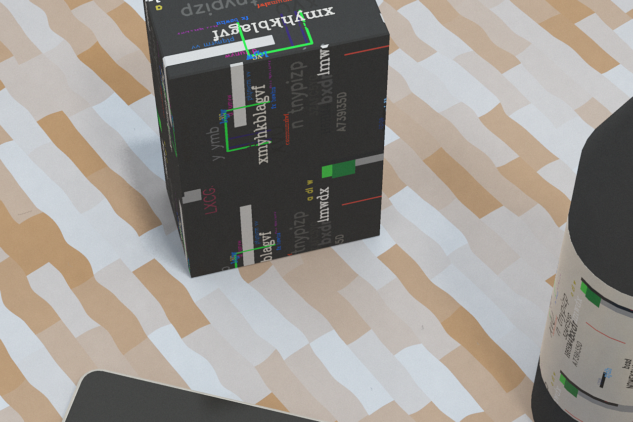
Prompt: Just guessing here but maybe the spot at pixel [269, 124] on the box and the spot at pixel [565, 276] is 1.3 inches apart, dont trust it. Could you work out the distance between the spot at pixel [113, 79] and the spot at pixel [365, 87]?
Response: 8.7 inches.

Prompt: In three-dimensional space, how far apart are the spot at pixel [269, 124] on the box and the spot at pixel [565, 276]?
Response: 6.4 inches.

